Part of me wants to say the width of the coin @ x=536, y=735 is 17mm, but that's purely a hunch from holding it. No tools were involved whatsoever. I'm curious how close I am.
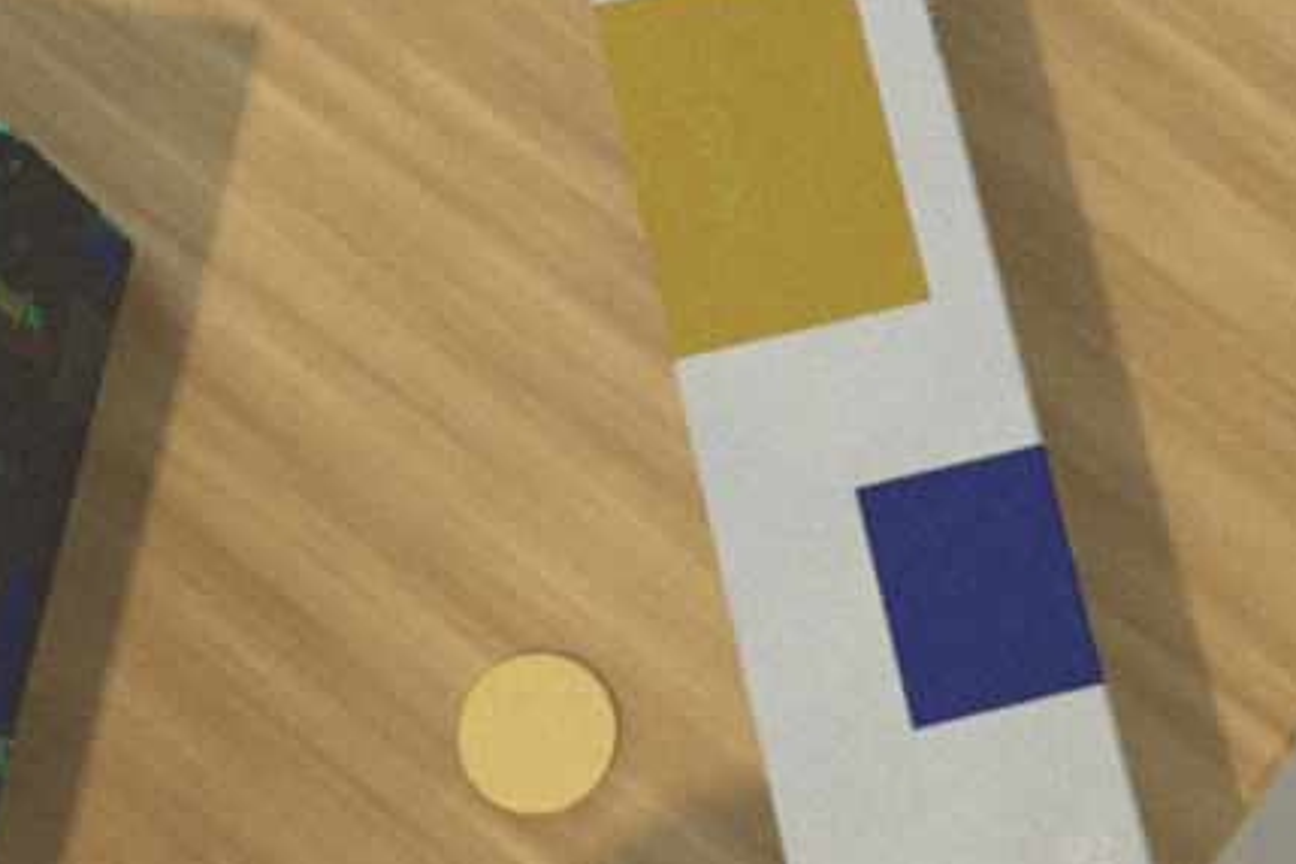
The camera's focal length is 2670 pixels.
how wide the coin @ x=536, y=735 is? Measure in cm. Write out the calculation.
Distance from the camera ≈ 36.7 cm
Opposite edges: (460, 734), (614, 734)
Size in pixels = 614 − 460 = 154 px
Real size = distance from the camera × size in pixels ÷ focal length = 36.7 × 154 ÷ 2670 = 2.1 cm
